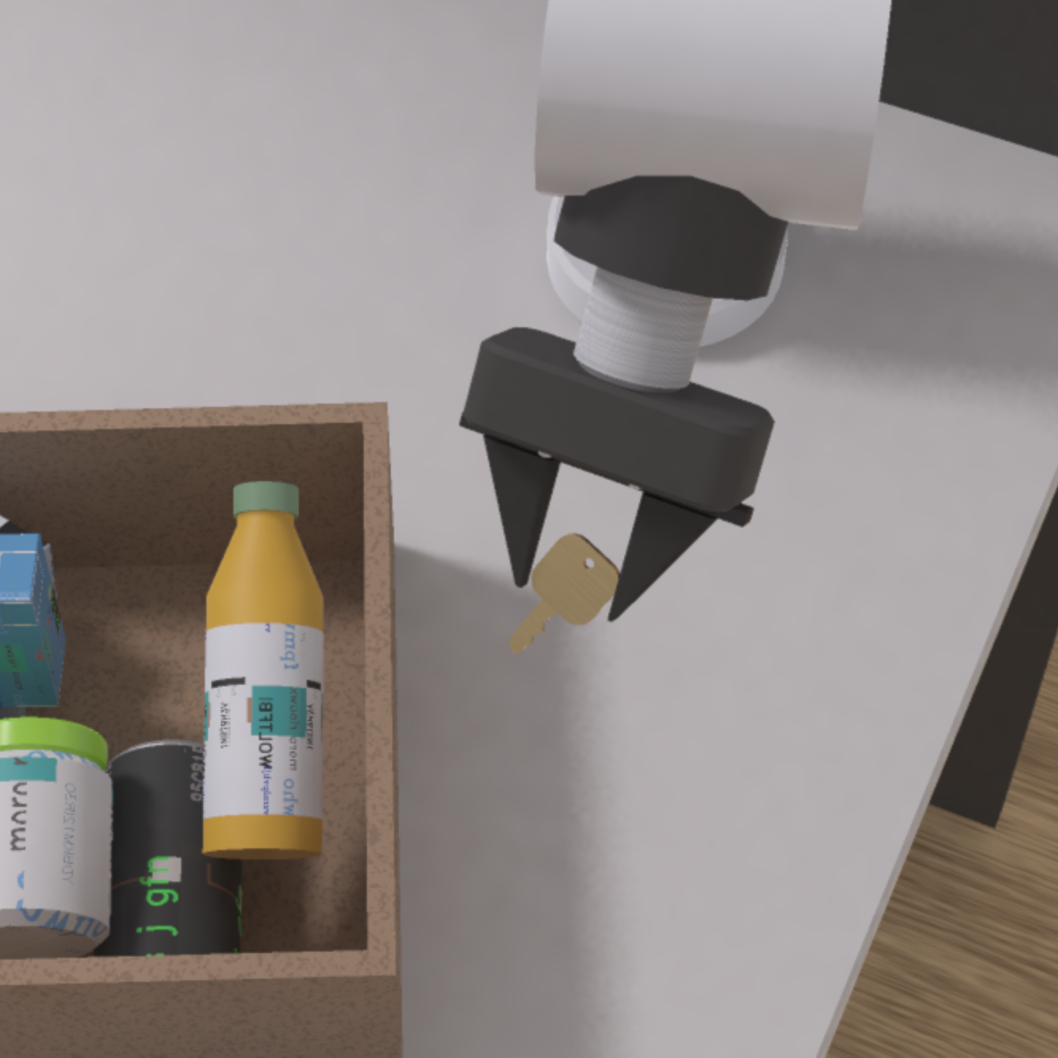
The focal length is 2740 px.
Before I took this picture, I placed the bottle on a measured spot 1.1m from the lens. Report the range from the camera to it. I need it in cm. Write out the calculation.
Distance = 110.0 cm, as given
There's nothing to calculate: the depth is 110.0 cm.
